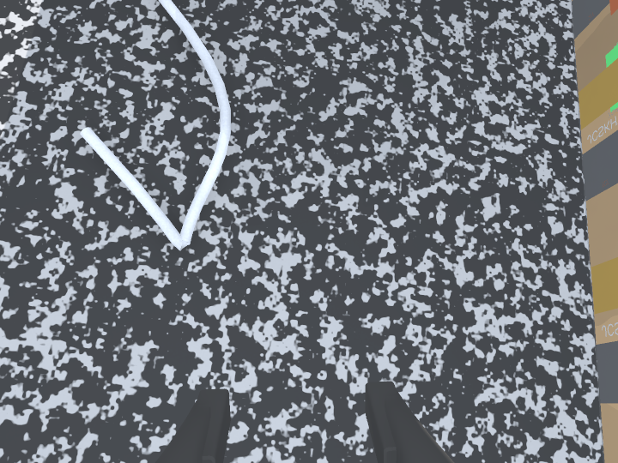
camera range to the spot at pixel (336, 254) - 8 in.
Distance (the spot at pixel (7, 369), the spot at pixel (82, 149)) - 3.1 in.
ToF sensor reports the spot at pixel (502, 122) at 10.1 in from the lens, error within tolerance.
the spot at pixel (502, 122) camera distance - 10.1 in.
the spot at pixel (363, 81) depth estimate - 9.9 in.
